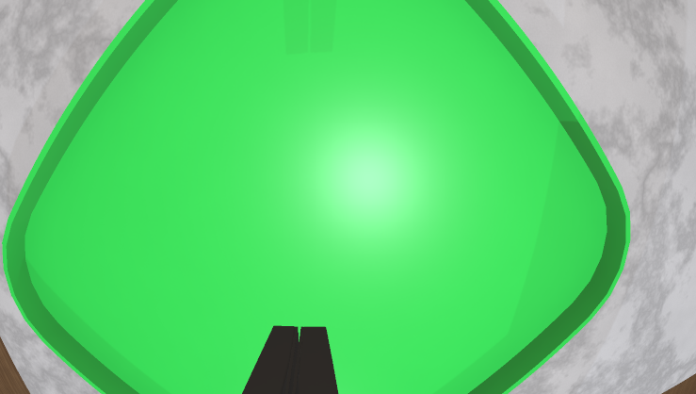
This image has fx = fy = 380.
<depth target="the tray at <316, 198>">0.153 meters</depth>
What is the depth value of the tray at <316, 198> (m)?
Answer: 0.153 meters.
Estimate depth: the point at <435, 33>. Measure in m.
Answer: 0.139 meters.
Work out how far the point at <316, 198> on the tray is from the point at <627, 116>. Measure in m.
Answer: 0.162 meters.
